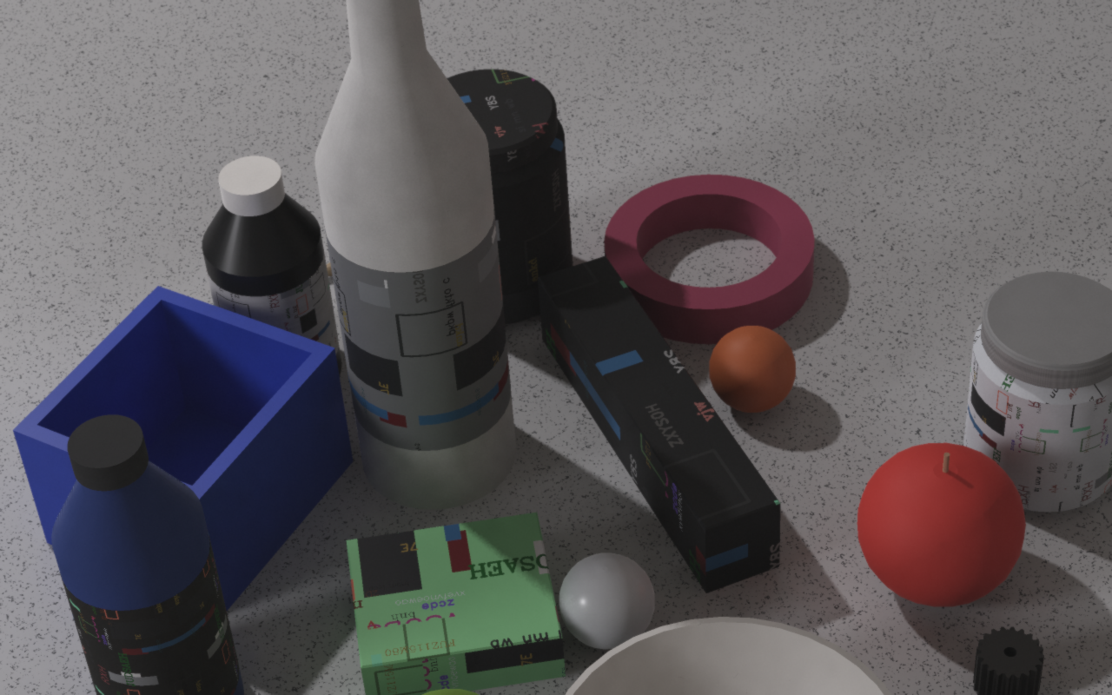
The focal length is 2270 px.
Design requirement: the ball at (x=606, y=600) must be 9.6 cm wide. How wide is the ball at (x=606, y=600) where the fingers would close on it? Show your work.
Depth ≈ 100.2 cm
Opposite edges: (564, 621), (648, 577)
Size in pixels = sqrt((648 - 564)^2 + (621 - 577)^2) = 95 px
Actual size = depth * size in pixels / focal length = 100.2 * 95 / 2270 = 4.2 cm
